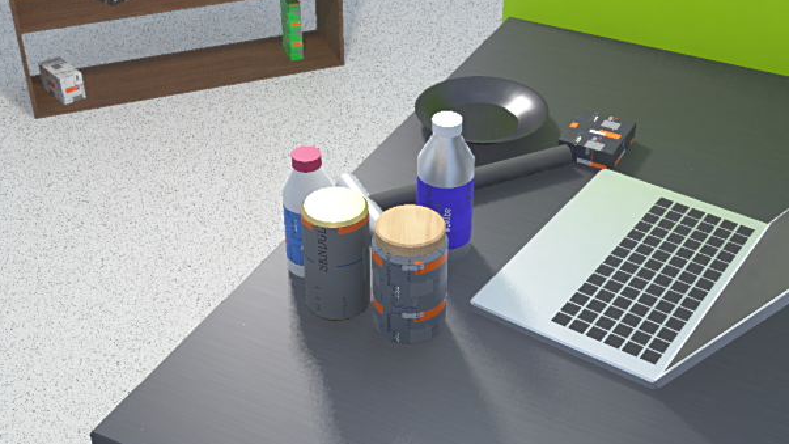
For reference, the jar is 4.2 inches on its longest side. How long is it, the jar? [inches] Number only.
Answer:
4.2
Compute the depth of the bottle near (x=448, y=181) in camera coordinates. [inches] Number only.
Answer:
35.5
